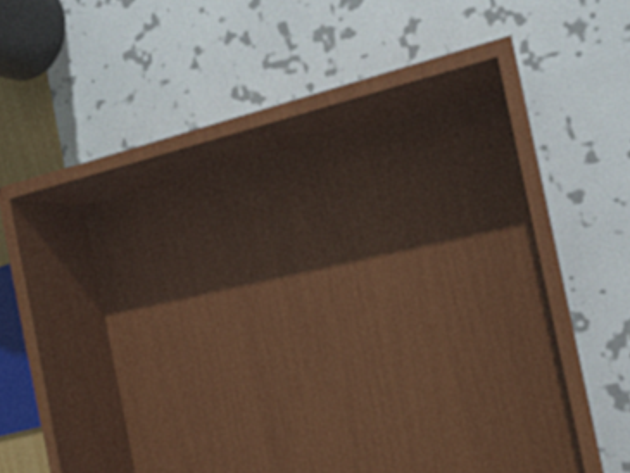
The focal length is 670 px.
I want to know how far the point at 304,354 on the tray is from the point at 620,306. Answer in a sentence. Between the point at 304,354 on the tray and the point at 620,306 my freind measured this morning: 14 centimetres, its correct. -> That's given as 14 centimetres.
